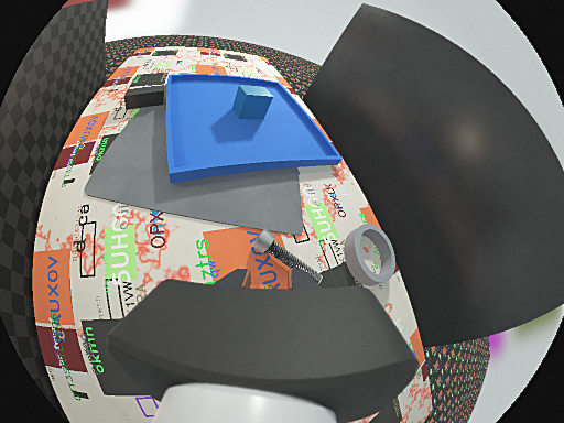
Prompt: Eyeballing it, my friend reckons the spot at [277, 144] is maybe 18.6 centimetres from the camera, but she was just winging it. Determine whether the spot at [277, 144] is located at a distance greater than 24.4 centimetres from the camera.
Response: Yes.

